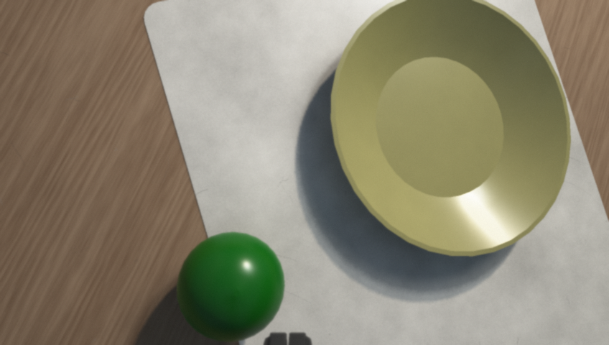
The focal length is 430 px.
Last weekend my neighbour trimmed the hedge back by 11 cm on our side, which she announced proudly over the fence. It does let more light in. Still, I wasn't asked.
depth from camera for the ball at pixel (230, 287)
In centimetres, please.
20.5 cm
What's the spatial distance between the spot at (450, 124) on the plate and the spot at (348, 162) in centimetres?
9.1 cm
